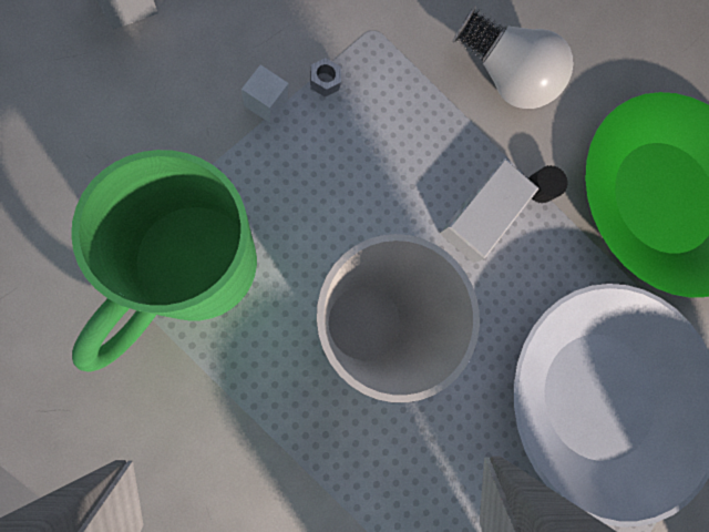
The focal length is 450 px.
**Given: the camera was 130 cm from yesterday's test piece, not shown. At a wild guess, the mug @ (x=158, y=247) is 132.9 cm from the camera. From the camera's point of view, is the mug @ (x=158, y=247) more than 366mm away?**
No.

